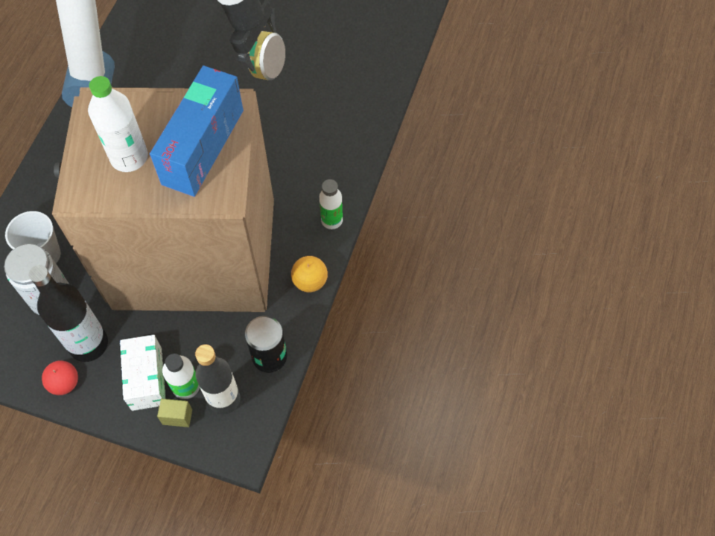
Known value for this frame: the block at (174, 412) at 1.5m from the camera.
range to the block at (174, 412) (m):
1.5
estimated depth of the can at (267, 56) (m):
1.5
